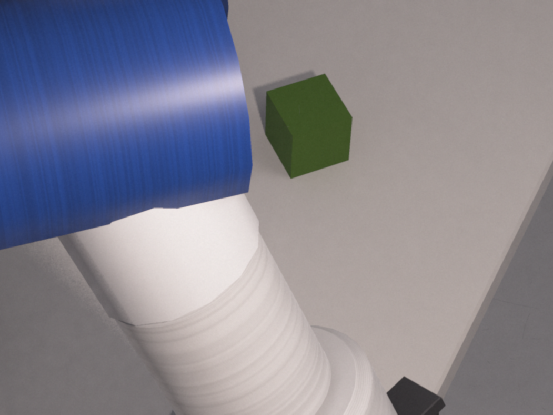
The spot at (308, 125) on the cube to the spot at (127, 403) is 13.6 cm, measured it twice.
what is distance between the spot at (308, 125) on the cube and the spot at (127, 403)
13.6 cm

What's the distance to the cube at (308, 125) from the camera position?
66.3 cm

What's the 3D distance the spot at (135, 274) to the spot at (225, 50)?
6.1 cm

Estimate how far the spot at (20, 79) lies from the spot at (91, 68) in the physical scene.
1.5 cm

